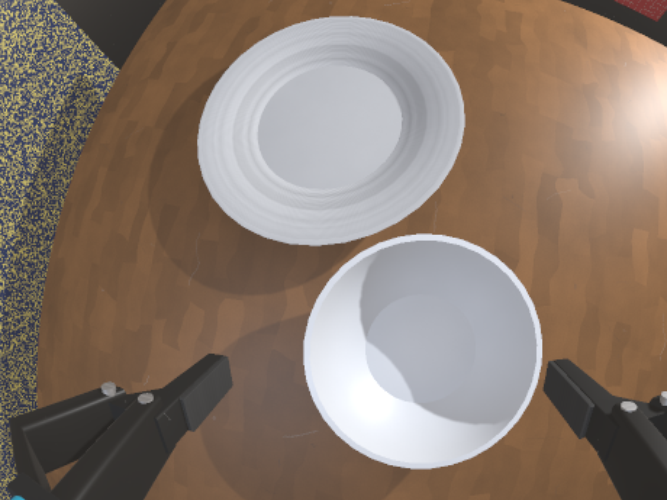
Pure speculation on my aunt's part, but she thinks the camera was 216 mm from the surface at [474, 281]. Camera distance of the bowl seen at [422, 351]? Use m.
Approx. 0.17 m.

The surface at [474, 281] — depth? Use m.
Approx. 0.16 m.

